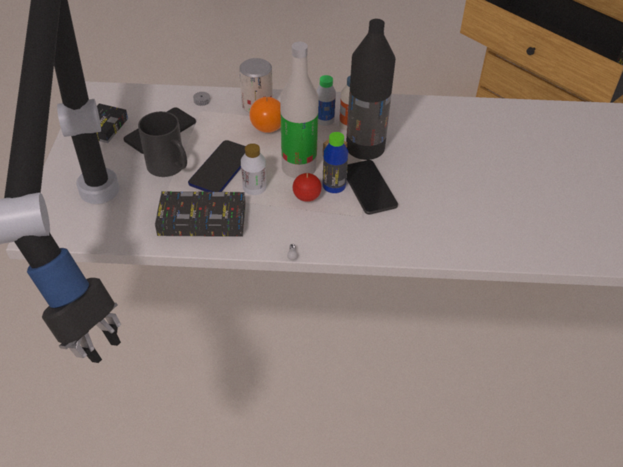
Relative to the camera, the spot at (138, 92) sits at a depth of 1731 millimeters.
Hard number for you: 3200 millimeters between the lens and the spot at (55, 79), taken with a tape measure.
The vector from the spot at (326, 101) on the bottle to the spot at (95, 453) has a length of 1183 millimeters.
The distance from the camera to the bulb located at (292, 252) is 1352 millimeters.
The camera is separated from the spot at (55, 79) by 3200 millimeters.
